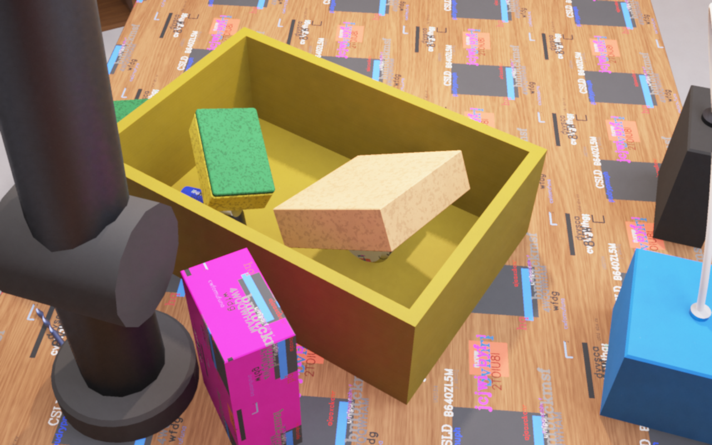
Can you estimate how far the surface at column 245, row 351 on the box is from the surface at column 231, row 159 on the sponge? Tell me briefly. About 27.6 cm.
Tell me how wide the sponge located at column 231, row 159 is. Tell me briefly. Roughly 7.1 cm.
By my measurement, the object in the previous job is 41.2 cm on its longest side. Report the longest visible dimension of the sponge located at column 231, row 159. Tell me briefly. 10.5 cm end to end.
